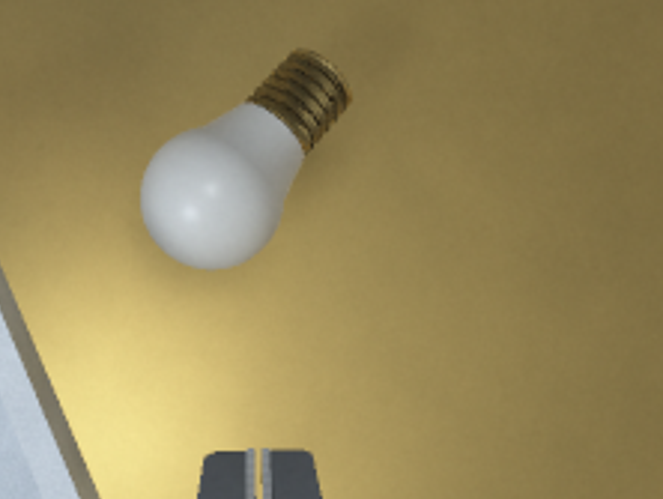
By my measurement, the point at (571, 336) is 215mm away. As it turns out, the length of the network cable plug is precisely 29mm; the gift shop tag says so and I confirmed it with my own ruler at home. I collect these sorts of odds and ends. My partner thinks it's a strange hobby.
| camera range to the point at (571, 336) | 215mm |
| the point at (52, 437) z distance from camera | 140mm |
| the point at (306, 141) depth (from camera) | 192mm |
